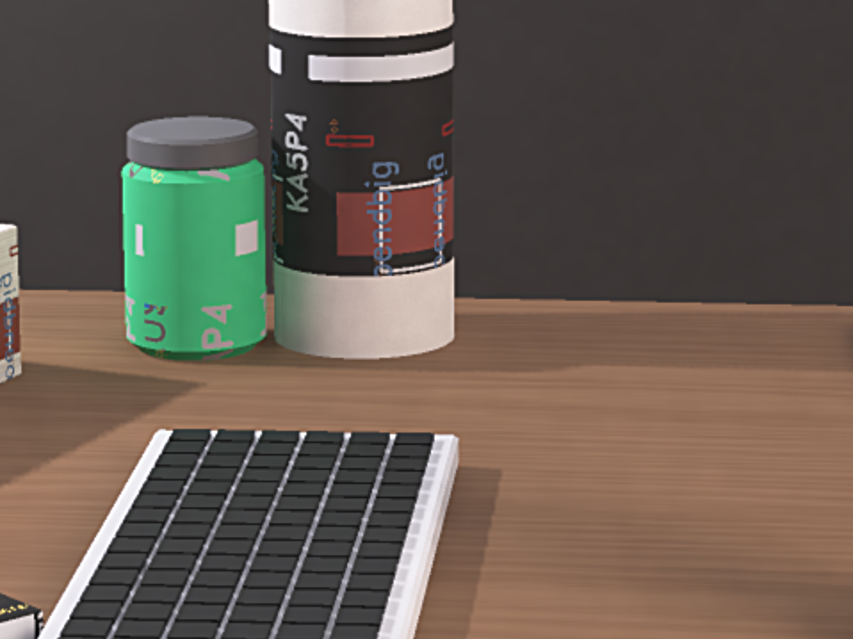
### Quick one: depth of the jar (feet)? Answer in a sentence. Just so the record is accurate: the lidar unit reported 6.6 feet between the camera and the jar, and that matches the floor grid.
That's given as 6.6 feet.

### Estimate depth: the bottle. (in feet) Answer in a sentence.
That's 6.6 feet.

